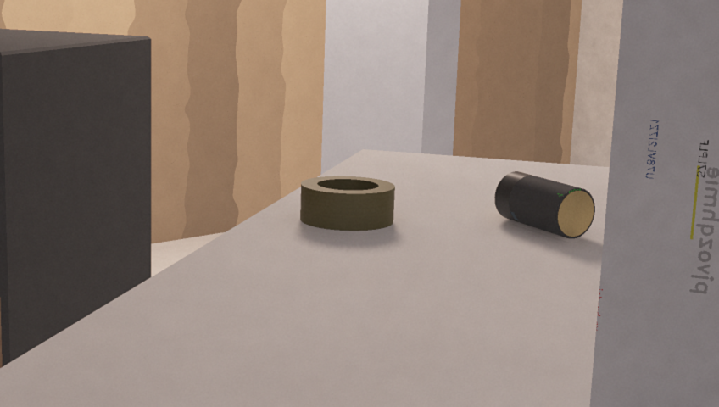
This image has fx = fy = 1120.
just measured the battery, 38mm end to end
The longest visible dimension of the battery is 38mm.
